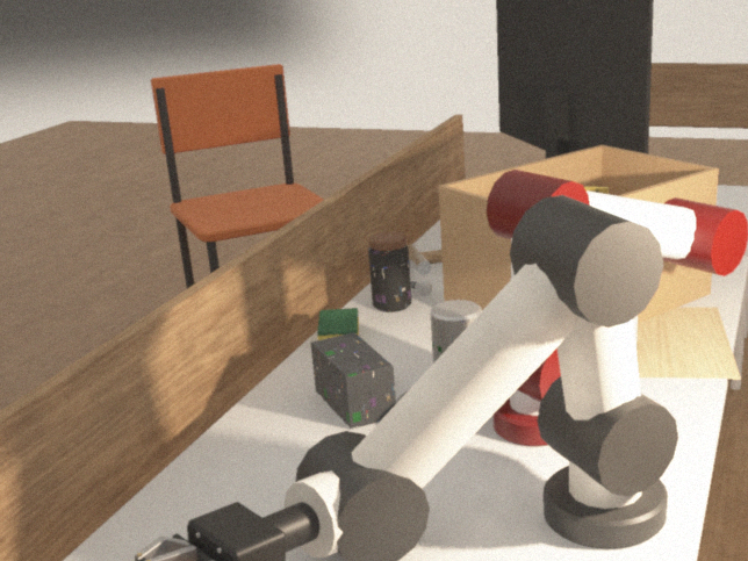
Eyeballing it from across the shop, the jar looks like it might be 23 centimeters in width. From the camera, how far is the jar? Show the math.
Real size: about 6.6 cm
Edge pixels: (369, 273), (409, 270)
Size in pixels = sqrt((409 - 369)^2 + (273 - 270)^2) = 40 px
Focal length: about 1030 px
Depth = focal length * real size / size in pixels = 1030 * 6.6 / 40 = 169.9 cm
